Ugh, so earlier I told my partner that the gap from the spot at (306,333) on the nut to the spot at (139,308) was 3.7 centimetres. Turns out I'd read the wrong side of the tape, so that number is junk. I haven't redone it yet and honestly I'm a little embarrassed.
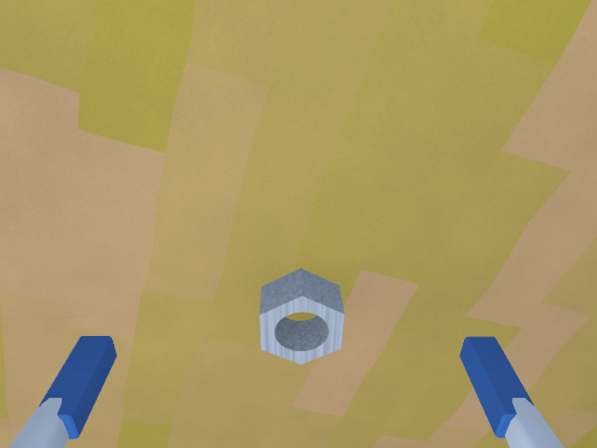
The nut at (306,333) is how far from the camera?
14.2 centimetres
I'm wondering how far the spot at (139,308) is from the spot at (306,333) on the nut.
5.7 centimetres
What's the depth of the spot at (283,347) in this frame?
13.4 centimetres
